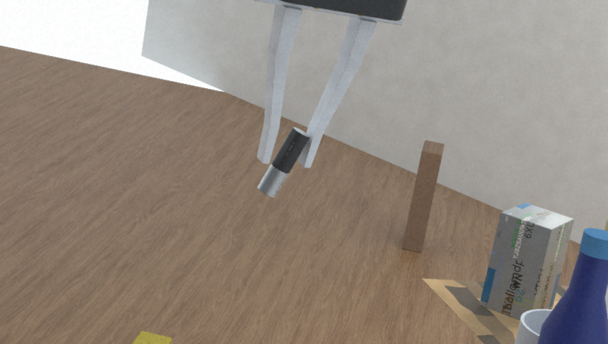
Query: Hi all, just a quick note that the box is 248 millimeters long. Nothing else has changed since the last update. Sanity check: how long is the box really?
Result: 248 millimeters
